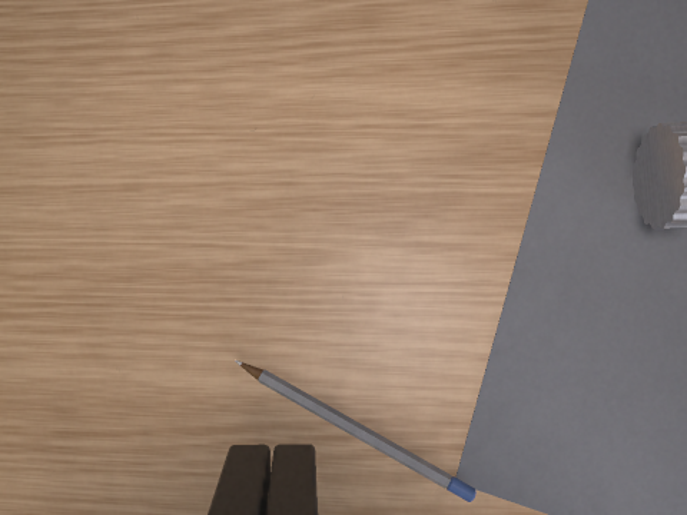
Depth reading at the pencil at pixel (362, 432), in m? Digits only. 0.274
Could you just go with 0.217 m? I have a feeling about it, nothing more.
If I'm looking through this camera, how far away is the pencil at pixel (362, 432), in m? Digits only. 0.274
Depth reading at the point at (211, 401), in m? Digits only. 0.287
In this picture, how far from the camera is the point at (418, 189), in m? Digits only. 0.294
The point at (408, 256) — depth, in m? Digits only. 0.29
